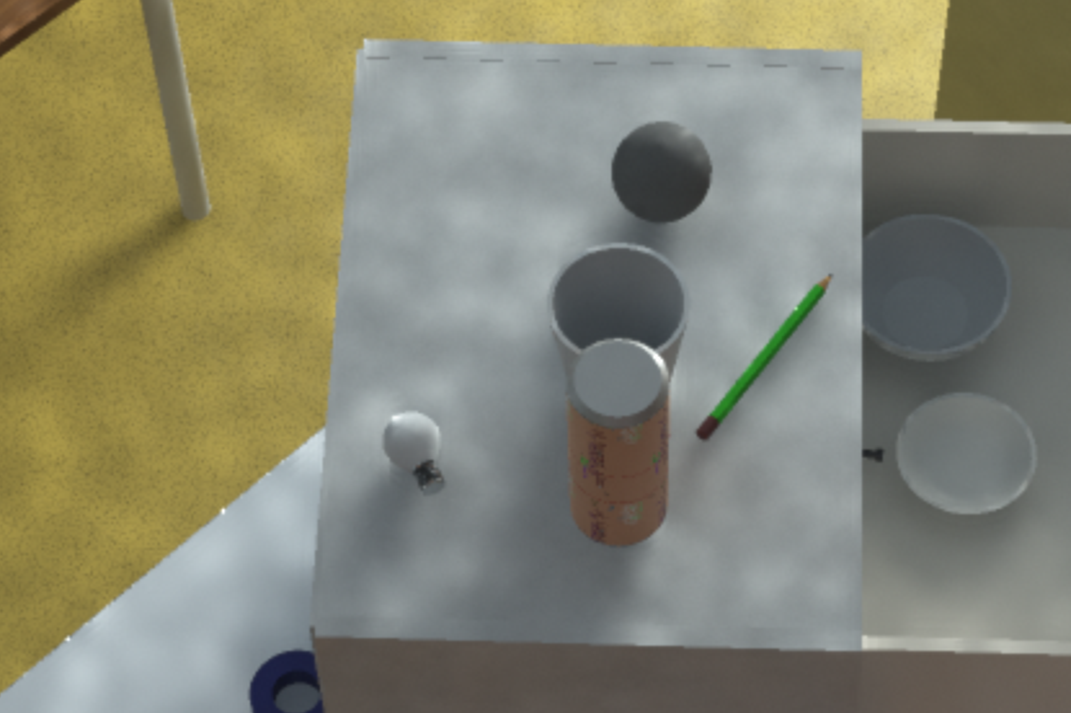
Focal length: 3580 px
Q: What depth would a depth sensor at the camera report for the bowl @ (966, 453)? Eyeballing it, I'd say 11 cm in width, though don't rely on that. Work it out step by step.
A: Real span ~ 8.2 cm
Opposite edges: (896, 453), (1036, 453)
Apparent span = 1036 - 896 = 140 px
Distance = focal length * real span / apparent span = 3580 * 8.2 / 140 = 209.7 cm
